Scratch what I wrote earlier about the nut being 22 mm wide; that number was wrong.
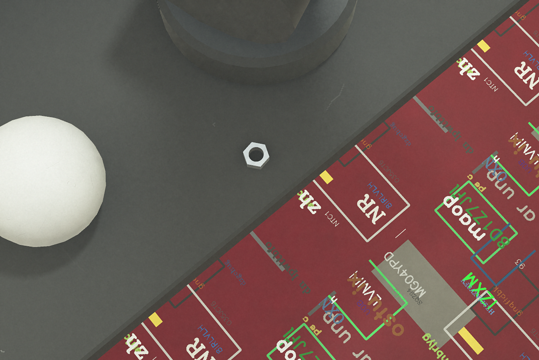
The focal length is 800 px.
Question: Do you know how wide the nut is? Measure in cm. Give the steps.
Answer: Distance ≈ 43.9 cm
Endpoints: (245, 159), (267, 151)
Span in pixels = sqrt((267 - 245)^2 + (159 - 151)^2) = 23 px
Physical span = distance * span in pixels / focal length = 43.9 * 23 / 800 = 1.3 cm
